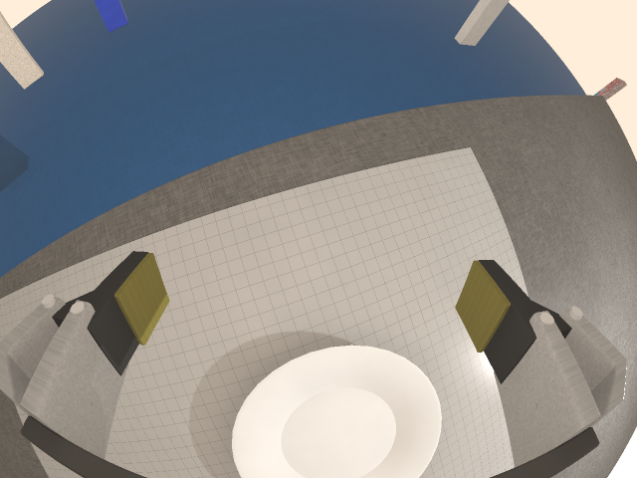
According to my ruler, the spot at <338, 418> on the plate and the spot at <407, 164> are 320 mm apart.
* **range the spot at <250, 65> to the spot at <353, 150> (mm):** 1795
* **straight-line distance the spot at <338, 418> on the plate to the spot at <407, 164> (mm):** 320
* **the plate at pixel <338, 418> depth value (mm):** 252
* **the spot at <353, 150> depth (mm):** 332
